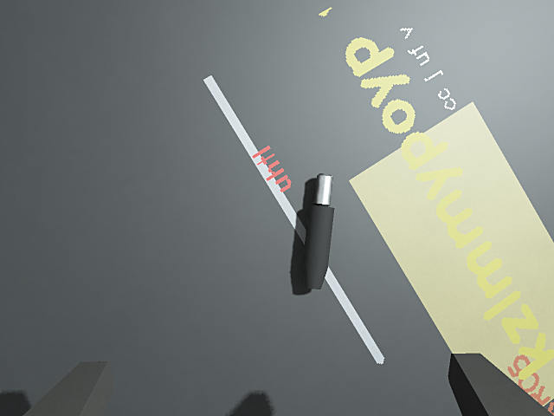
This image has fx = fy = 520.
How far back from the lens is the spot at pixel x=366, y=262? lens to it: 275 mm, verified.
That's given as 275 mm.
